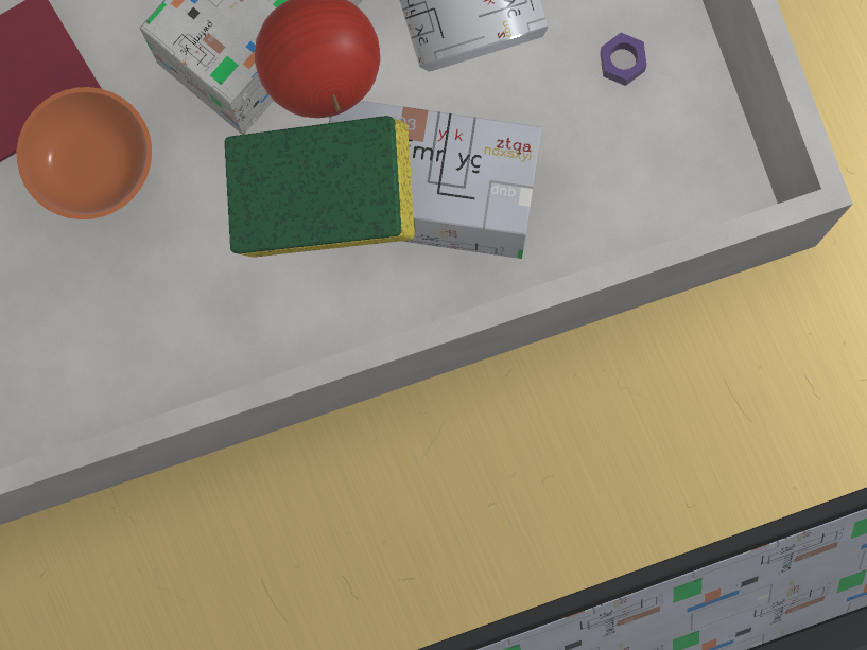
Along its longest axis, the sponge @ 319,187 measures 10.6cm.
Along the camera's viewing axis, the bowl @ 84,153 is 126.3cm out.
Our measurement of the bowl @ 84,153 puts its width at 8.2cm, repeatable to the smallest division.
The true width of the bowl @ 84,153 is 8.2cm.
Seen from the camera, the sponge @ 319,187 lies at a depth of 121.3cm.
